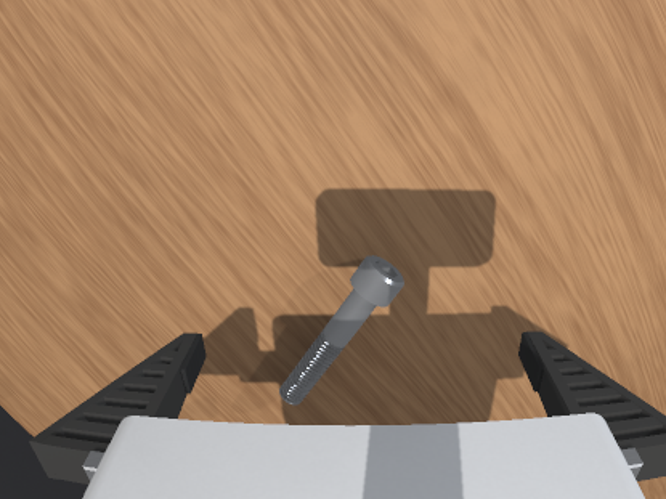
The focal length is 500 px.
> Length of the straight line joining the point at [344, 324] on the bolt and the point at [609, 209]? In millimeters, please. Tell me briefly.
I get 122 mm.
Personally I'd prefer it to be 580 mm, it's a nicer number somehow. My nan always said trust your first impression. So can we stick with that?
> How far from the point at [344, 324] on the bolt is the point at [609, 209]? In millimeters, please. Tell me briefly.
Close to 122 mm.
